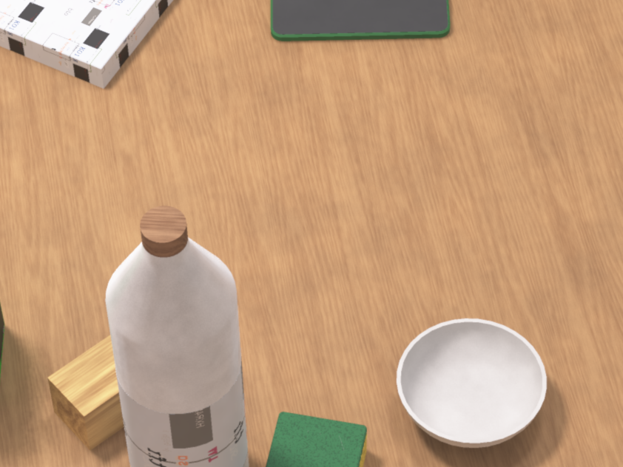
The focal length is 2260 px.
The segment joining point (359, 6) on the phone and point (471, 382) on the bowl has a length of 1.3 ft.
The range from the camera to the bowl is 5.7 ft.
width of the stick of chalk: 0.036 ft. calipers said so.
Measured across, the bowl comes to 0.4 ft.
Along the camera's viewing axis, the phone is 6.5 ft out.
